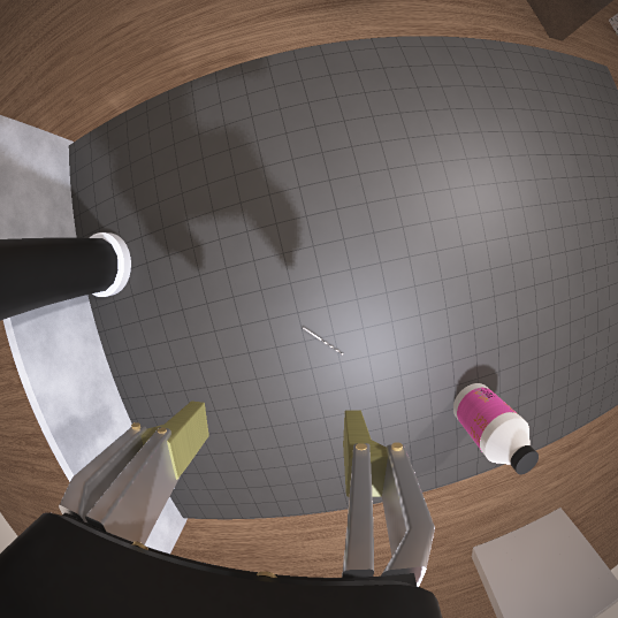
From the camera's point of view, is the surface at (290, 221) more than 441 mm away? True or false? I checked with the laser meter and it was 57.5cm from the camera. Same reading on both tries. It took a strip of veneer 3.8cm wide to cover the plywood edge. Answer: true
